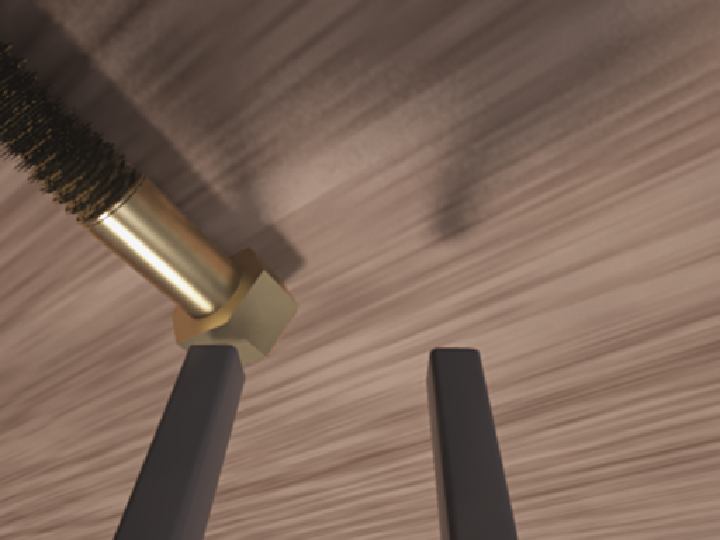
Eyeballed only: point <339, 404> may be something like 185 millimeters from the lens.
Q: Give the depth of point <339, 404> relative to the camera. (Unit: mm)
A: 203 millimeters.
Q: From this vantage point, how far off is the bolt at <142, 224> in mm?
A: 110 millimeters.
